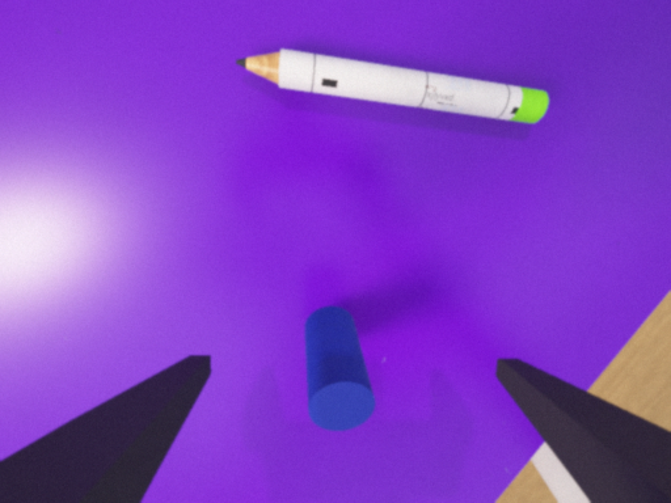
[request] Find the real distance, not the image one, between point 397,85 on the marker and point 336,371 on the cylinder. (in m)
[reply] approximately 0.135 m
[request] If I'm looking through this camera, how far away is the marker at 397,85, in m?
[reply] approximately 0.156 m
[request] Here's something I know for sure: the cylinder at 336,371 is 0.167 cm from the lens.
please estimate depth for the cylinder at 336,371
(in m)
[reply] 0.167 cm can't be right. It looks like about 0.167 m.
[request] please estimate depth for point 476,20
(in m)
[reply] approximately 0.162 m
